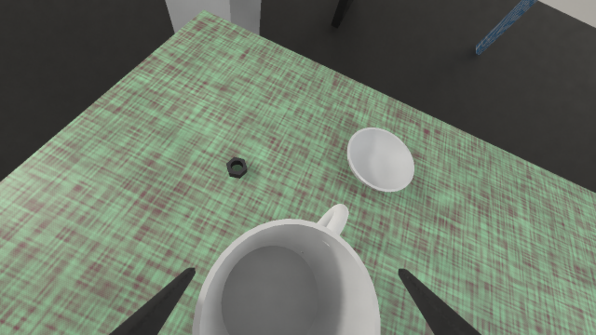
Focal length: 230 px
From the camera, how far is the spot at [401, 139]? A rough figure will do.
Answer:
Roughly 0.32 meters.
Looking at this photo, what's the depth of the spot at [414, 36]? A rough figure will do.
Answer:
Close to 2.01 meters.
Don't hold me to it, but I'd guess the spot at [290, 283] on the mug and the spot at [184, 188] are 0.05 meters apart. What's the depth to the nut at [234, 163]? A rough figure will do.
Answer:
Estimated at 0.25 meters.
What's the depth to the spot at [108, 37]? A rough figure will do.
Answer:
Approximately 1.33 meters.
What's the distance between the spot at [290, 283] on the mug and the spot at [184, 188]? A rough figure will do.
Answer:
They're about 0.14 meters apart.
